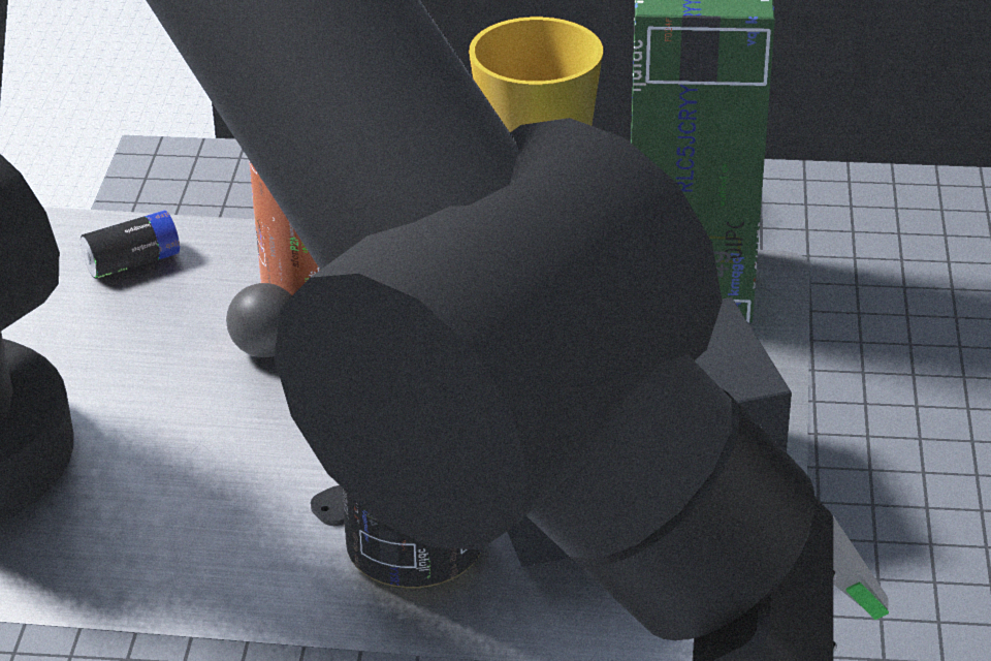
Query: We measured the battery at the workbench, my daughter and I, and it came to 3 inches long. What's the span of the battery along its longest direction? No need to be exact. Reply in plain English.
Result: You said it's 3 inches.
